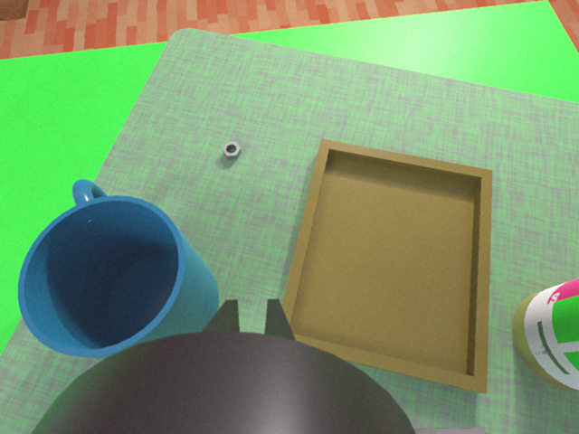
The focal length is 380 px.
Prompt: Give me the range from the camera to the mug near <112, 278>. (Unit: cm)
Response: Roughly 26.1 centimeters.

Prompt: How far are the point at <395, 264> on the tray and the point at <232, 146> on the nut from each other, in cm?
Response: Roughly 15.9 centimeters.

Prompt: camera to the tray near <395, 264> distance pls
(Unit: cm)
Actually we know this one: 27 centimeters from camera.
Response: 27 centimeters.

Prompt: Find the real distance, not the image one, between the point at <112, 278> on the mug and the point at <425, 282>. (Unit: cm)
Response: Roughly 21.6 centimeters.

